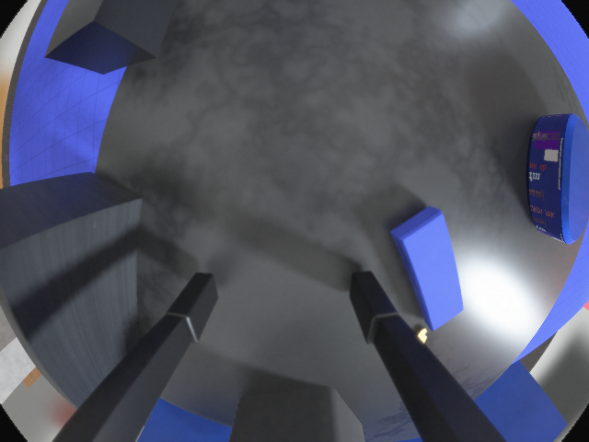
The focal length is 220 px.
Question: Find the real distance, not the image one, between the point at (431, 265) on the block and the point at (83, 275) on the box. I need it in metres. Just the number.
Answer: 0.147

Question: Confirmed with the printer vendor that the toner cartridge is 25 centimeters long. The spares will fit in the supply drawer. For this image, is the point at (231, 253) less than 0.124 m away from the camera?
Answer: Yep.

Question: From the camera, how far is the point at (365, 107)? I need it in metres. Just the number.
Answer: 0.075

